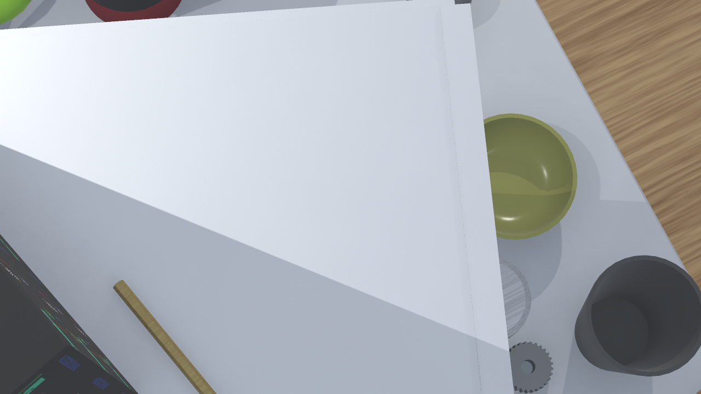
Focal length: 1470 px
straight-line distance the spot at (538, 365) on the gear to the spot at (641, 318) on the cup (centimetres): 8.2
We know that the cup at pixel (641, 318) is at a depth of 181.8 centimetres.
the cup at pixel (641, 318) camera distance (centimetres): 181.8
